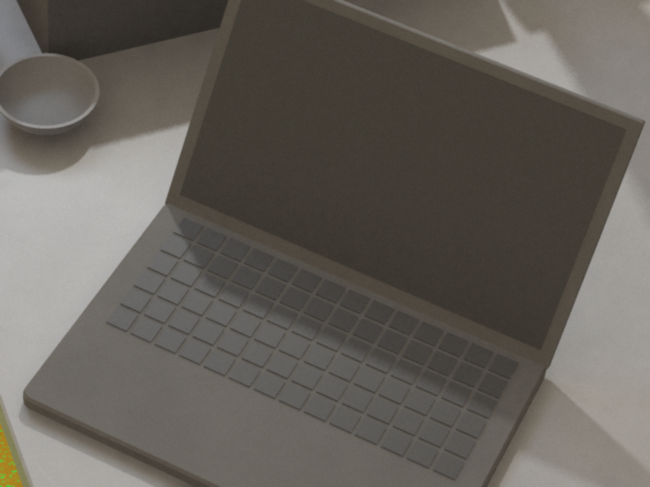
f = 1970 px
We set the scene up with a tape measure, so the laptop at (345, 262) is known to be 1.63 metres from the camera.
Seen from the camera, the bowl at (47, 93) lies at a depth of 1.76 metres.
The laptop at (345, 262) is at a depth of 1.63 metres.
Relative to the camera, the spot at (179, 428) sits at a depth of 1.52 metres.
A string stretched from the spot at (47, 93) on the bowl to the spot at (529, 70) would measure 0.45 metres.
